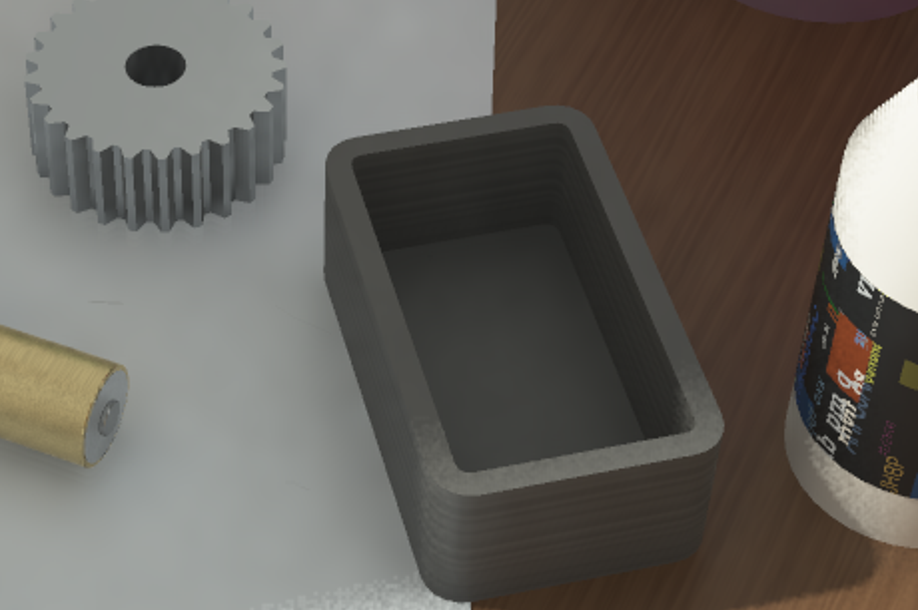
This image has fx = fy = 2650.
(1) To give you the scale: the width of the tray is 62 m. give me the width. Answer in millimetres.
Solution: Roughly 62 mm. The 62 m figure must have the wrong number or unit.
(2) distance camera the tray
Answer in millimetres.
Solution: 532 mm
